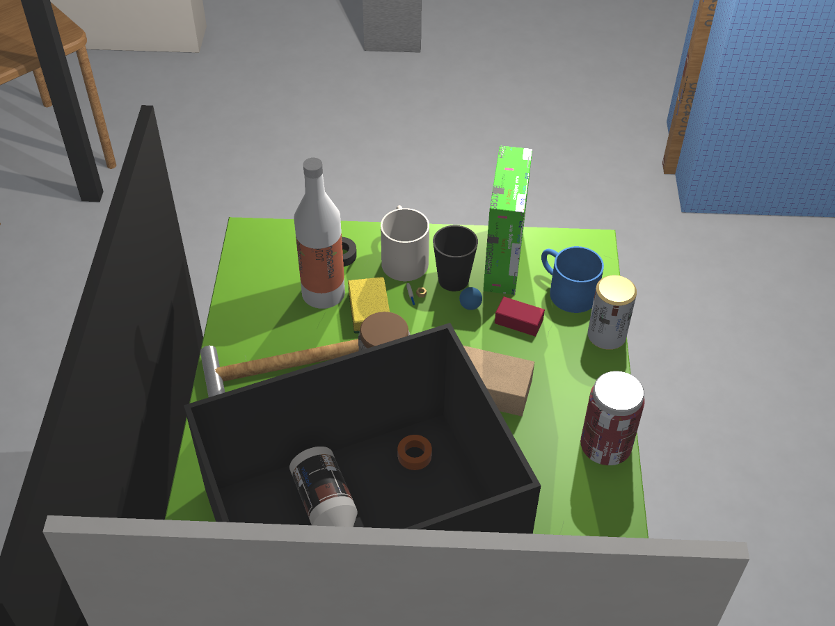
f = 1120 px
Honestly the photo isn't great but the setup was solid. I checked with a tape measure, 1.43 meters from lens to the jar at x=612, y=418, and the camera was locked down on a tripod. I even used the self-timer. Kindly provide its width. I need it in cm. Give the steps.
Distance from the camera ≈ 143.0 cm (your figure)
Opposite edges: (586, 412), (639, 423)
Apparent size = √((639 - 586)² + (423 - 412)²) = 54 px
Actual size = distance from the camera × apparent size / focal length = 143.0 × 54 / 1120 = 6.9 cm
